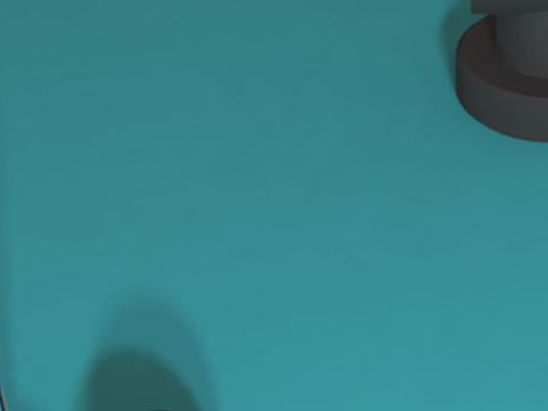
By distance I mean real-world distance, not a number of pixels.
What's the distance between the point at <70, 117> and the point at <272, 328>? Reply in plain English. It's about 25.8 cm.
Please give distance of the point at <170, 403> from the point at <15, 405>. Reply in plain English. About 8.4 cm.
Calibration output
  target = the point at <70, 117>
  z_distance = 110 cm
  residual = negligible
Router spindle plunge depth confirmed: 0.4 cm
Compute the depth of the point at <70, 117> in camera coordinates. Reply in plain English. That's given as 110 cm.
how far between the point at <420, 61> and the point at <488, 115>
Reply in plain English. I get 9.8 cm.
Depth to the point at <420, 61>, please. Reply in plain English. The depth is 113 cm.
